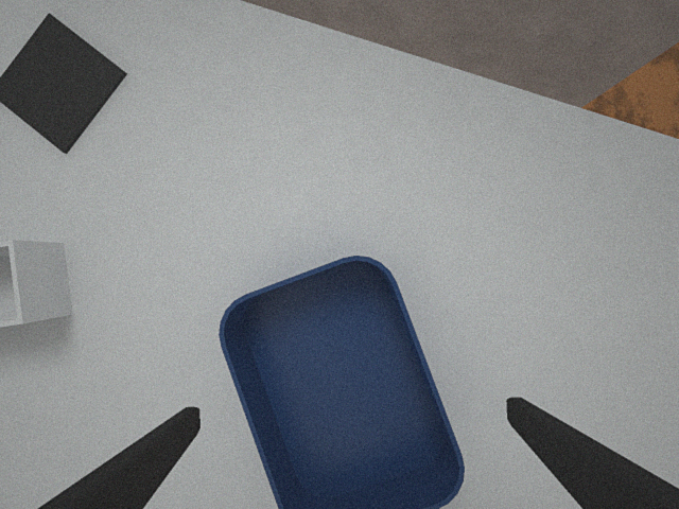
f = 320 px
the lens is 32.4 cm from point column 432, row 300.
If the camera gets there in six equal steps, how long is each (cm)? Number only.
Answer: 5.4
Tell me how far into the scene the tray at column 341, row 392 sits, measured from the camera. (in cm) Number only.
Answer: 32.3
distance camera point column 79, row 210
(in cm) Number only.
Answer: 34.4
